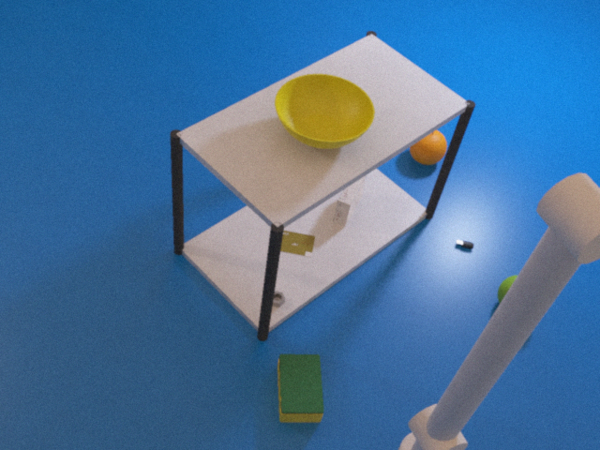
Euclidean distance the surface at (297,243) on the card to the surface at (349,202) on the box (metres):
0.13
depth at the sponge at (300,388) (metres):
1.27
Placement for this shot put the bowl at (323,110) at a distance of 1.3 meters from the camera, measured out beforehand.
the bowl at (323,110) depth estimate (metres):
1.3
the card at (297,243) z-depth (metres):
1.5
